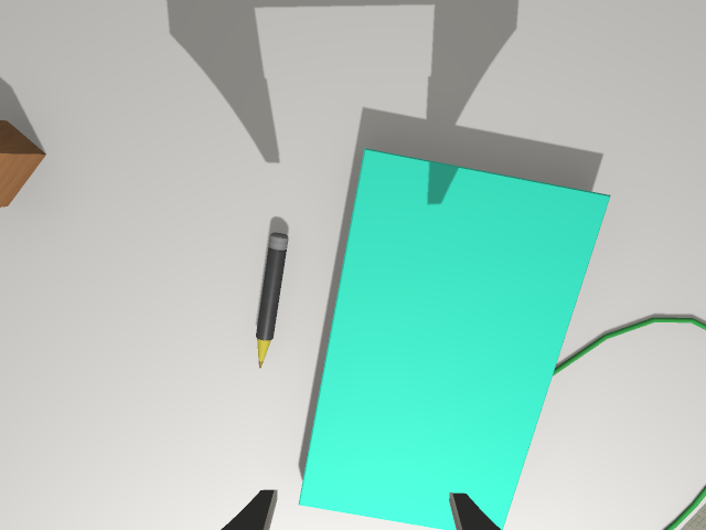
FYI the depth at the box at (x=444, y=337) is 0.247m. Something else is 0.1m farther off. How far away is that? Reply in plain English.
That comes to 0.347m.
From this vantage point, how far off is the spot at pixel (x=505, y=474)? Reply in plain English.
0.267m from the camera.
